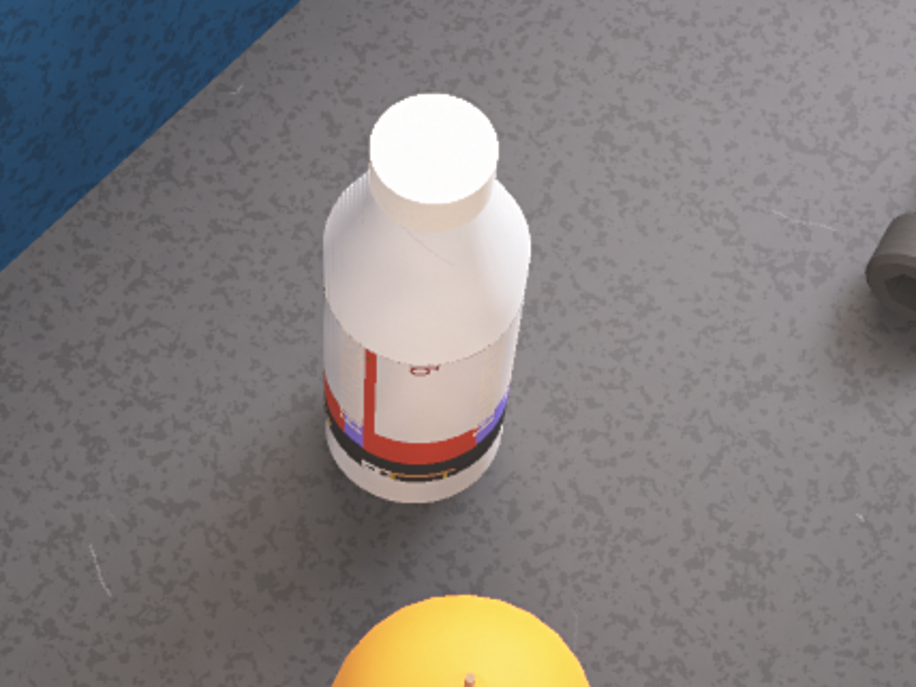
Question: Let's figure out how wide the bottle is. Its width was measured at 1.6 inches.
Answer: 1.6 inches.

